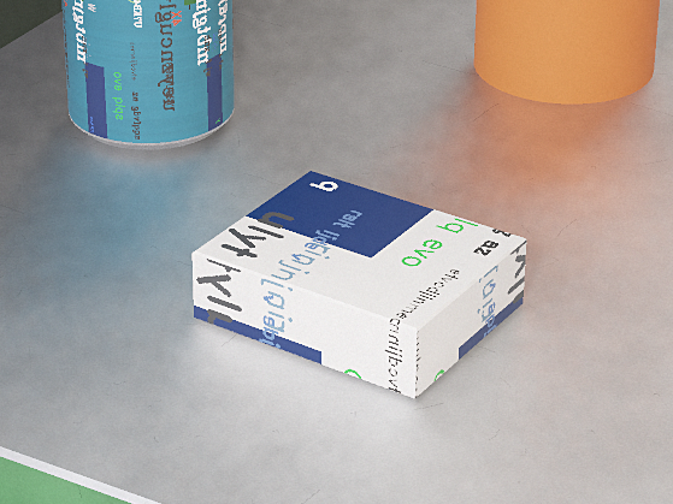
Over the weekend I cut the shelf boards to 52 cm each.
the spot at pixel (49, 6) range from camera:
120 cm
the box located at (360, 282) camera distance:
71 cm
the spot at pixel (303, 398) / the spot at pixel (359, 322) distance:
3 cm
